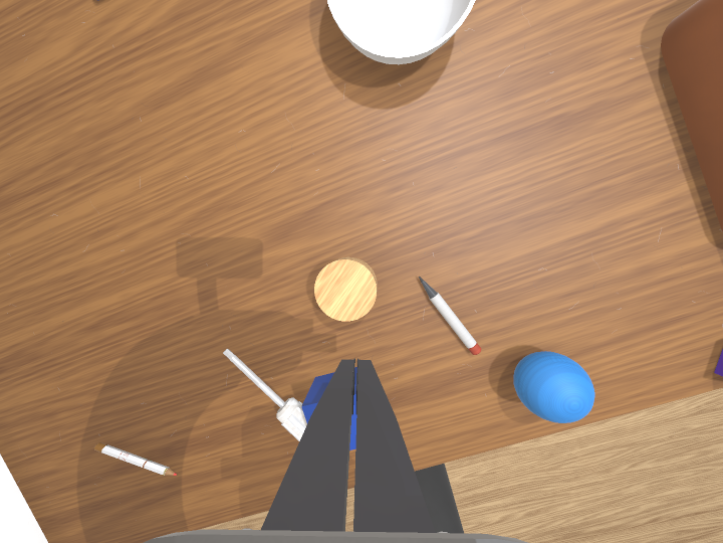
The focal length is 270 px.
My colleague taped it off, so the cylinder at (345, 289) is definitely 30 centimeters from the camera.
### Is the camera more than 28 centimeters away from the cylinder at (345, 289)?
yes

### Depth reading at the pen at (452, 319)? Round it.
The pen at (452, 319) sits 32 centimeters from the camera.

